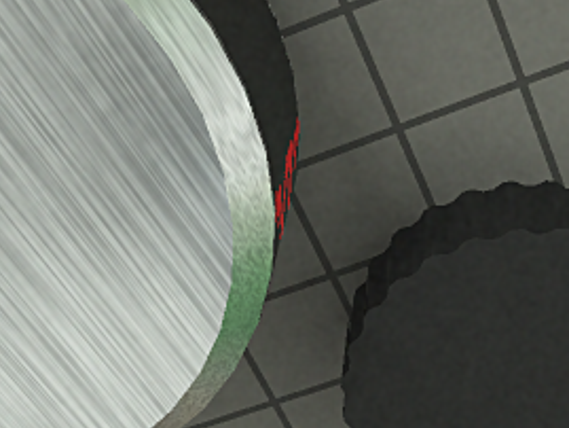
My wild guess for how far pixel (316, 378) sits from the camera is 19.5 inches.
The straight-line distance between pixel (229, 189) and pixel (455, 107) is 1.7 inches.
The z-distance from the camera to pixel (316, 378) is 6.5 inches.
